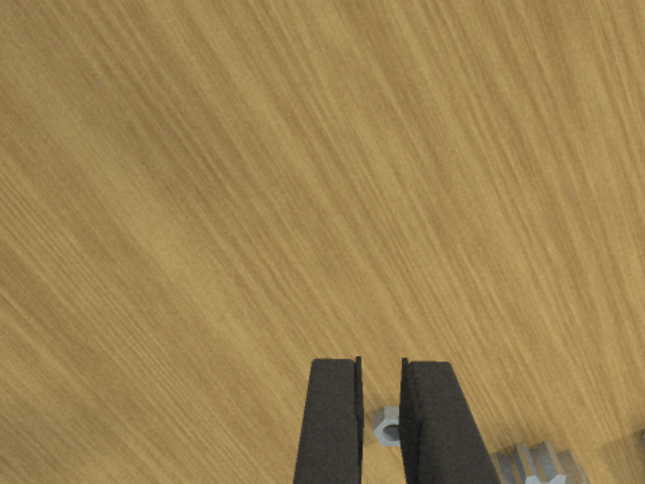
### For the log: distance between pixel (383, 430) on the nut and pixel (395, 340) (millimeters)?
approx 38 mm

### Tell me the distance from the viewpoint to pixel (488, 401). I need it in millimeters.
Maybe 192 mm.

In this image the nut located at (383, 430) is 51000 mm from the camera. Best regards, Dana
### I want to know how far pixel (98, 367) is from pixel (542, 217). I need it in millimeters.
~159 mm

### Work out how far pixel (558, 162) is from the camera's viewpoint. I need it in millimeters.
Looks like 153 mm.

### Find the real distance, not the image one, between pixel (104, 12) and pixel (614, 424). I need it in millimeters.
The distance is about 216 mm.

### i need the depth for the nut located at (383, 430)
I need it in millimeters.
That 51000 mm doesn't fit this picture. I'd estimate 196 mm.

